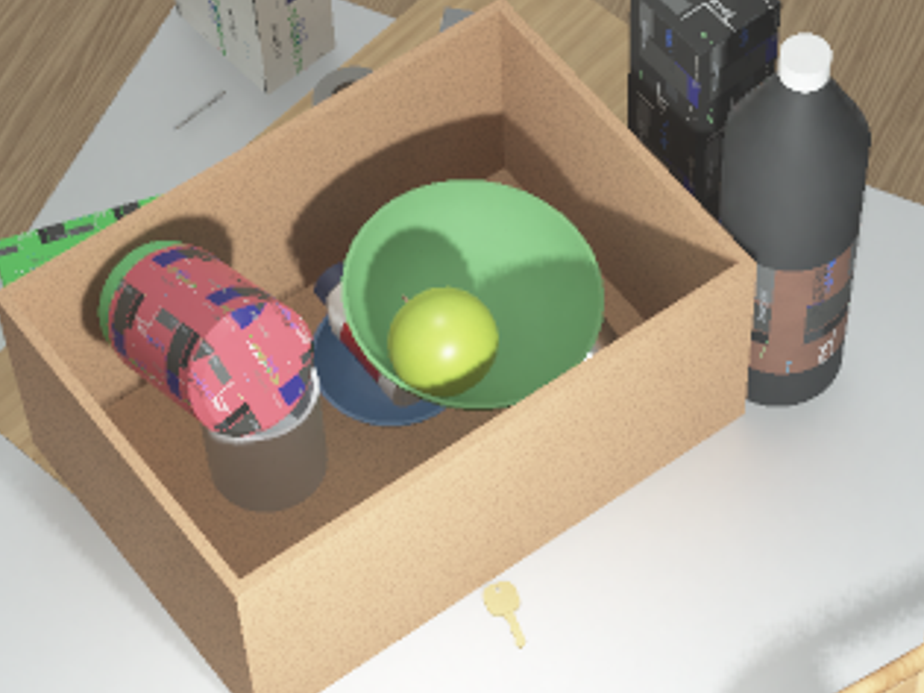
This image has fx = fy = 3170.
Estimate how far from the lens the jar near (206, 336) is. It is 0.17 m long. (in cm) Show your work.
Real size = 17.0 cm (as stated)
Endpoints: (115, 267), (294, 401)
Size in pixels = √((294 - 115)² + (401 - 267)²) = 224 px
Distance from the camera = focal length × real size / size in pixels = 3170 × 17.0 / 224 = 240.6 cm
